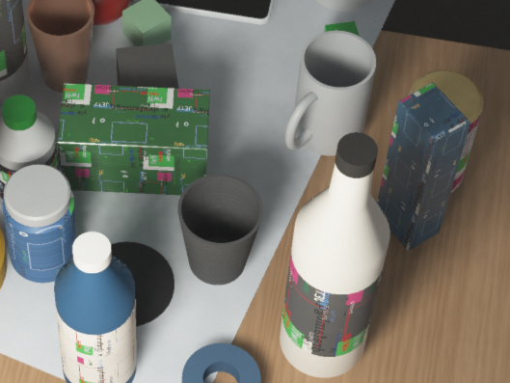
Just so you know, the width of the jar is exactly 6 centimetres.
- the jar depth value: 132 centimetres.
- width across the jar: 6 centimetres.
